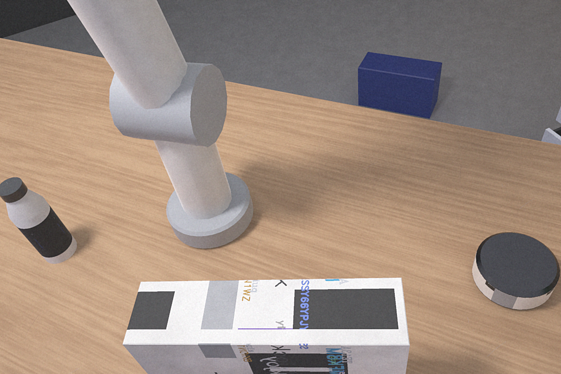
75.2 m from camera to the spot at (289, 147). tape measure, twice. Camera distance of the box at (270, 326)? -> 37.8cm
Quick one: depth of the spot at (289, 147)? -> It looks closer to 75.2cm, so I'd double-check that 75.2 m.
